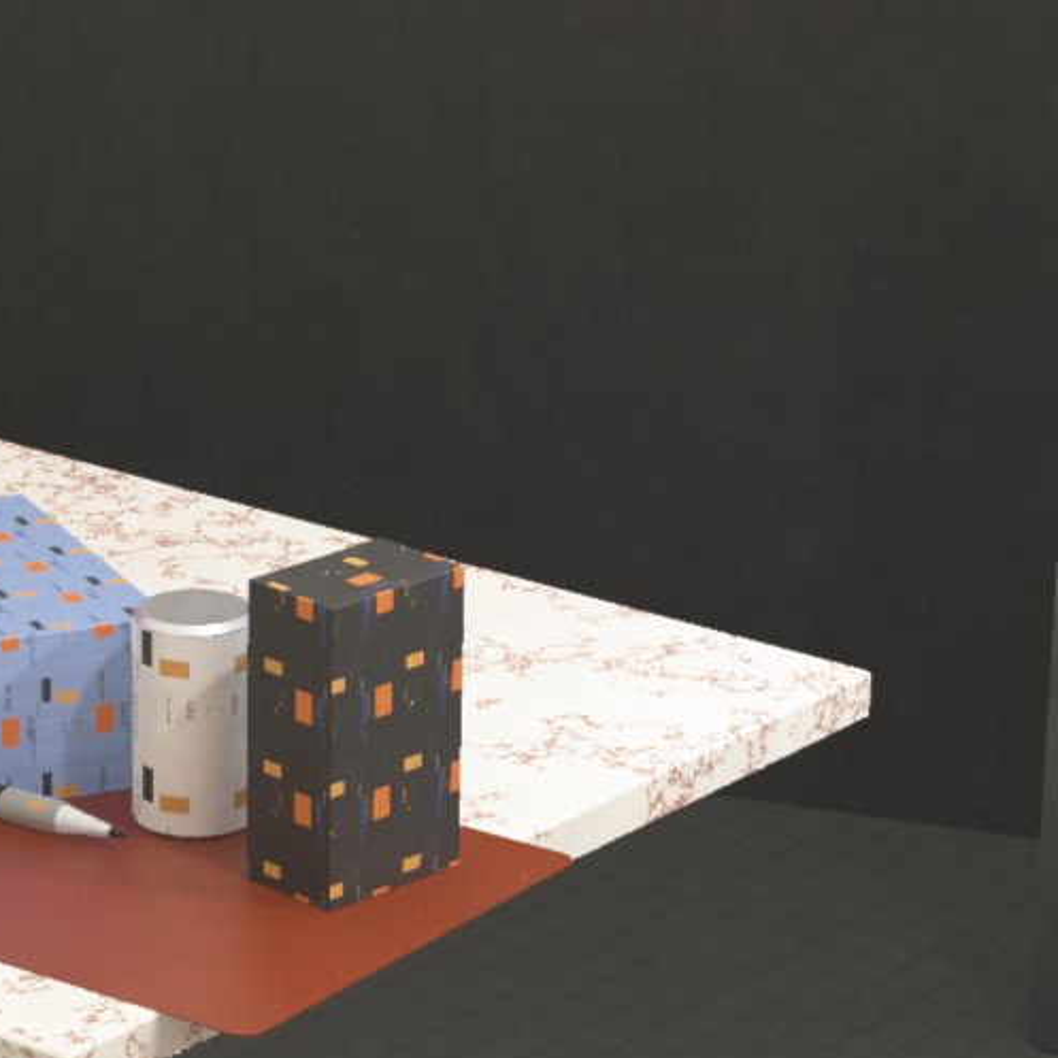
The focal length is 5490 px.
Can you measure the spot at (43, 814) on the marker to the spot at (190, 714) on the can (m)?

roughly 0.1 m

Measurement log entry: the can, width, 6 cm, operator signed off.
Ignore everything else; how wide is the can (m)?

0.06 m

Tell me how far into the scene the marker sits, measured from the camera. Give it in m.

roughly 2.93 m

